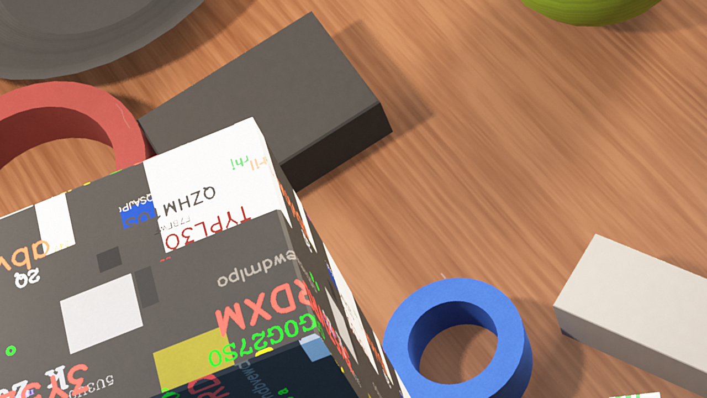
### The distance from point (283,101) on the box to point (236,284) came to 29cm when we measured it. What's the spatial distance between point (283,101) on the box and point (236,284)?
29cm

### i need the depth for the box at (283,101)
59cm

